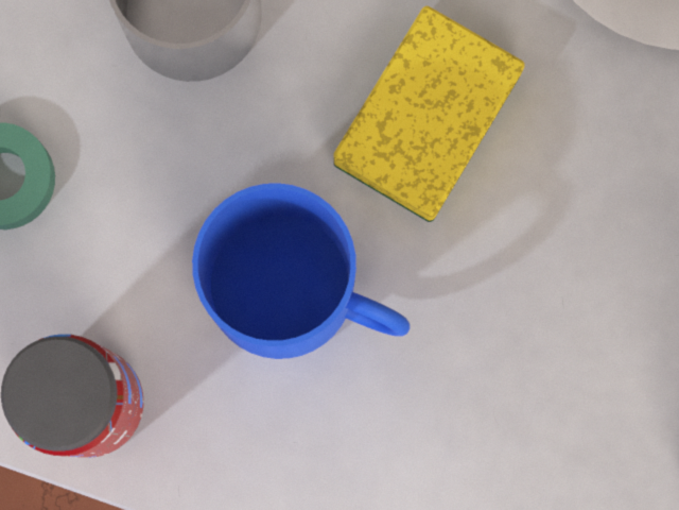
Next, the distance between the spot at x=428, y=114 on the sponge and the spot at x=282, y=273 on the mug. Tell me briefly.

Around 12.7 centimetres, point to point.

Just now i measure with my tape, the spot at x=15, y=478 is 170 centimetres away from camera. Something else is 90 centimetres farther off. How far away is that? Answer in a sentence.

That comes to 260 centimetres.

